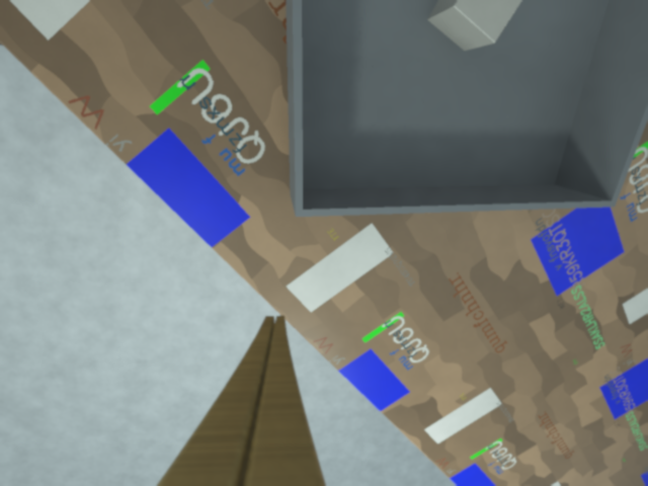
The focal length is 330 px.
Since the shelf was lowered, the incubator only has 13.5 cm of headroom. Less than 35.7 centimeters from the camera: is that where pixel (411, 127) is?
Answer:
Yep
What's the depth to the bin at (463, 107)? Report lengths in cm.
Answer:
28.9 centimeters
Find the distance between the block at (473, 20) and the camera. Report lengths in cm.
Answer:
22.7 centimeters
